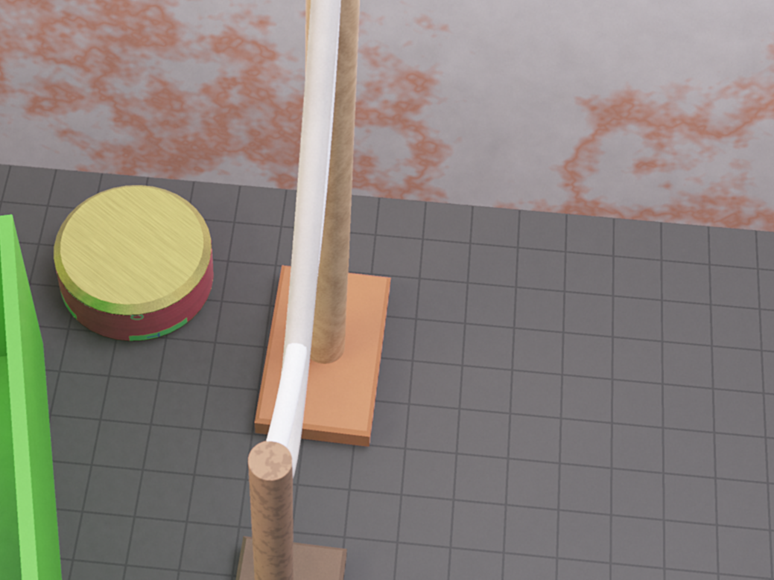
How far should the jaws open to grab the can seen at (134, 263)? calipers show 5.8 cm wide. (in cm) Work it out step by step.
Actual size ≈ 5.8 cm, as given
There's nothing to calculate: the width is 5.8 cm.
